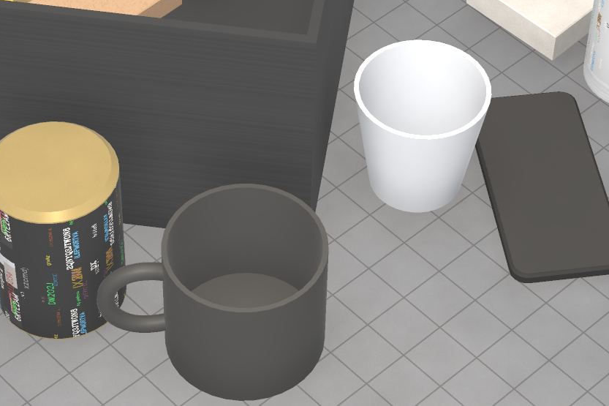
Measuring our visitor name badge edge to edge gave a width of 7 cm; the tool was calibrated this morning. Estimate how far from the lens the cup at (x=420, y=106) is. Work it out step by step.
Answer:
Actual span ≈ 7.4 cm
Opposite edges: (362, 135), (485, 114)
Span in the image = √((485 - 362)² + (135 - 114)²) = 125 px
Focal length ≈ 2130 px
Depth = focal length · actual span / span in the image = 2130 · 7.4 / 125 = 126.1 cm
